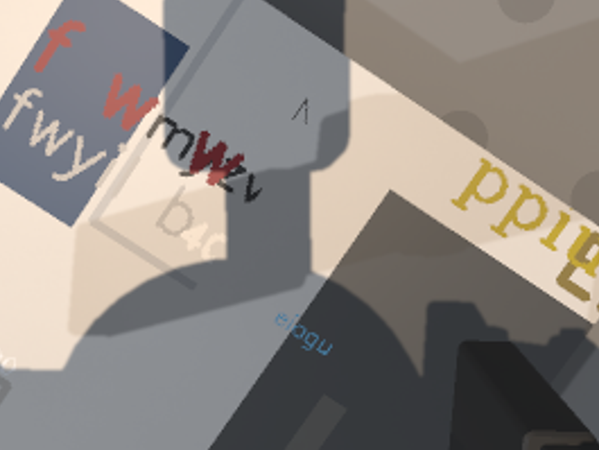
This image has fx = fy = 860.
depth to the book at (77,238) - 156 millimetres
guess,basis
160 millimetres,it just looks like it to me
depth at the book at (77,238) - 156 millimetres
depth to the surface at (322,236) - 161 millimetres
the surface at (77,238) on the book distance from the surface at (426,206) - 64 millimetres
